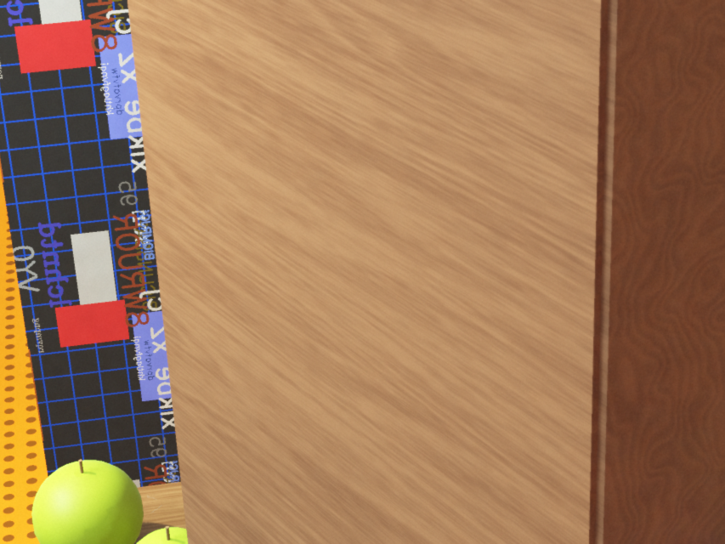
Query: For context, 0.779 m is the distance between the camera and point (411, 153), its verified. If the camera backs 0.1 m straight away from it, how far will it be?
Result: That comes to 0.879 m.
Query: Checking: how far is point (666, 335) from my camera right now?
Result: That's 0.727 m.
